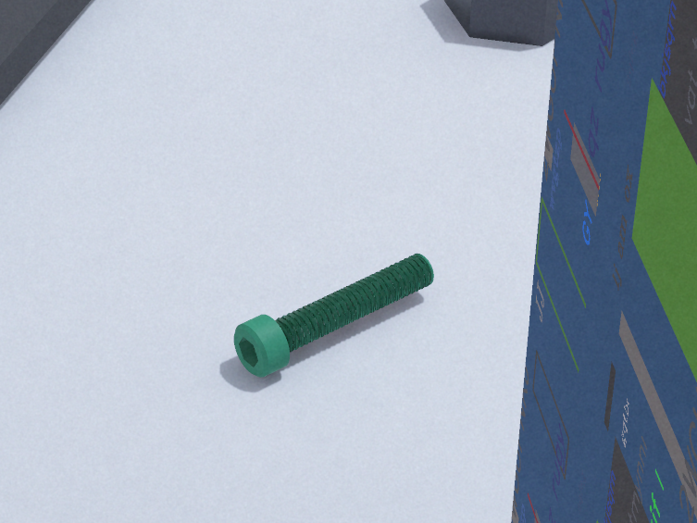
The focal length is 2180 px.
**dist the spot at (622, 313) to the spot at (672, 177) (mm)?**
About 24 mm, straight-line.

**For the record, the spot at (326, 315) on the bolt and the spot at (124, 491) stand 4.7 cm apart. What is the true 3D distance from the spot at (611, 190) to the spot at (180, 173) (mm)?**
I get 187 mm.

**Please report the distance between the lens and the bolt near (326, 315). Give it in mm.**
That's 354 mm.

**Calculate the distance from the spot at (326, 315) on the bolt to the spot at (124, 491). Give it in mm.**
It comes to 47 mm.

